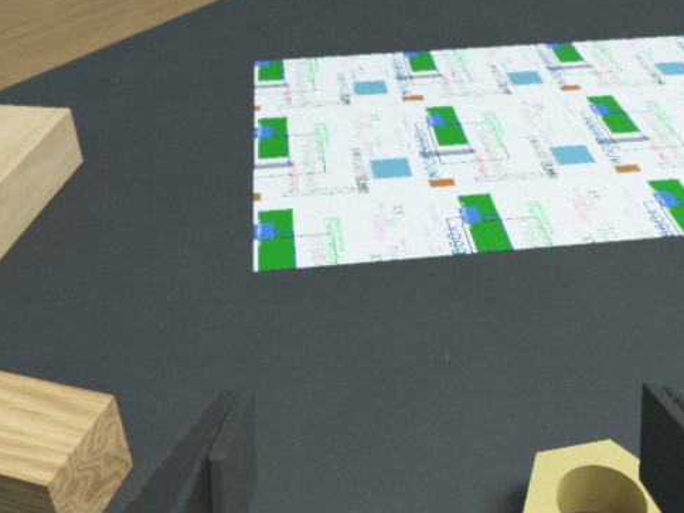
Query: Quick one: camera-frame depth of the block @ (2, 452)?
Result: 238 millimetres or so.
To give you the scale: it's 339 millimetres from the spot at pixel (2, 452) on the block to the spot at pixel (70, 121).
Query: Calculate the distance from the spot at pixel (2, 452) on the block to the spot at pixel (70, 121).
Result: It comes to 339 millimetres.
